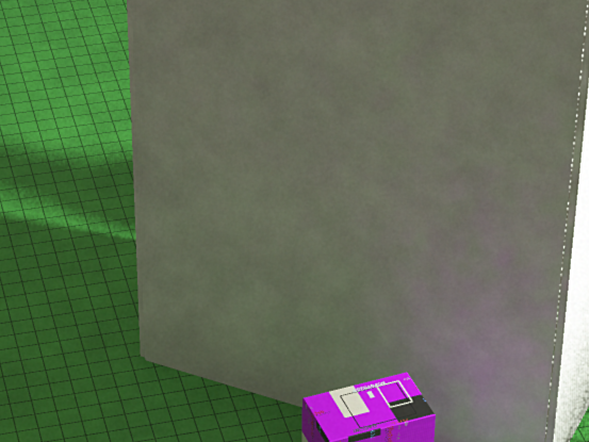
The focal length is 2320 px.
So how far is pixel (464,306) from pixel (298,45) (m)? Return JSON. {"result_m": 0.27}
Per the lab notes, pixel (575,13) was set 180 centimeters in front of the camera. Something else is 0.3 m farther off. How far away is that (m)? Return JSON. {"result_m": 2.1}
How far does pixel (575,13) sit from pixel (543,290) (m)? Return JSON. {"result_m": 0.27}
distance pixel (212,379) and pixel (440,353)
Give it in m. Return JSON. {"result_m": 0.25}
